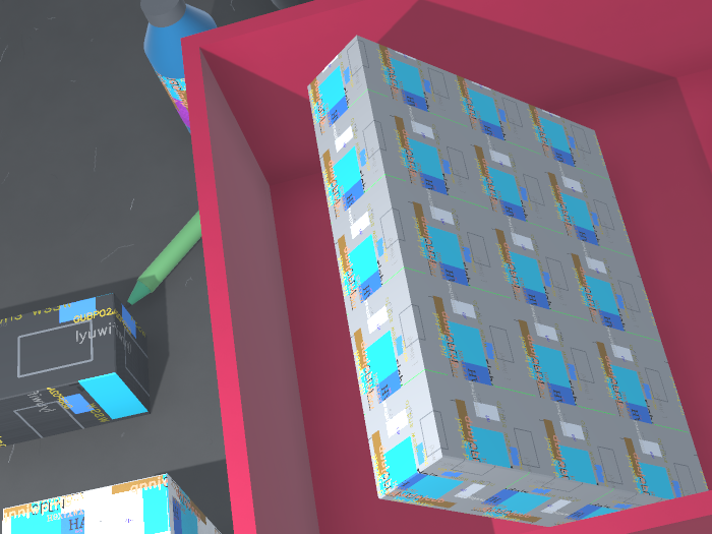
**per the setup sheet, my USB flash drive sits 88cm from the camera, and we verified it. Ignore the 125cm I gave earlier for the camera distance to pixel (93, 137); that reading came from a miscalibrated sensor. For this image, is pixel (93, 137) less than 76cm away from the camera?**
no

